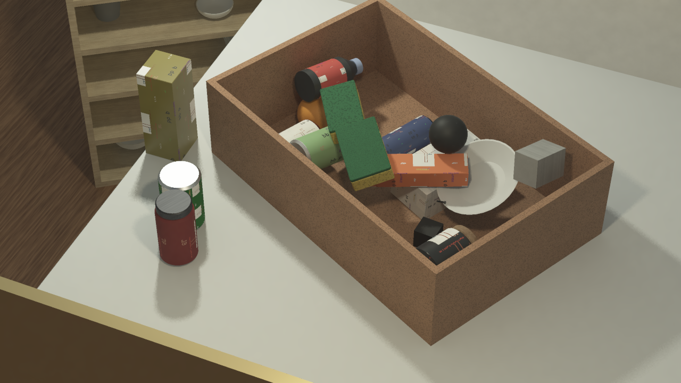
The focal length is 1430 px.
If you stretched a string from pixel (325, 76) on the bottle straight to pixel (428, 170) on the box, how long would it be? 0.9 ft
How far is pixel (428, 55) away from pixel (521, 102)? 0.8 ft
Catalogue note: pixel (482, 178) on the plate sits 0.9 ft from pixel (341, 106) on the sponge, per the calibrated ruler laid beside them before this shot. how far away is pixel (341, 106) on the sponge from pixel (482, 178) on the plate 0.9 ft
